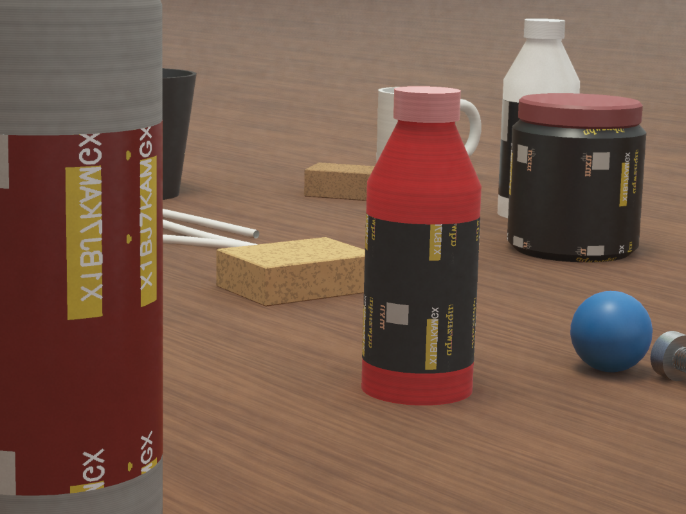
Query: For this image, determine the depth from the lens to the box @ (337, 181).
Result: 121 cm or so.
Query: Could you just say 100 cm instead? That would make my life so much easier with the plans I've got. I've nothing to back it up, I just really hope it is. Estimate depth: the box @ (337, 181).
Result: 121 cm.
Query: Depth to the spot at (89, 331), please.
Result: About 45.9 cm.
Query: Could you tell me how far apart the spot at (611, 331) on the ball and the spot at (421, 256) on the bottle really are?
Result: Straight line: 11.4 cm.
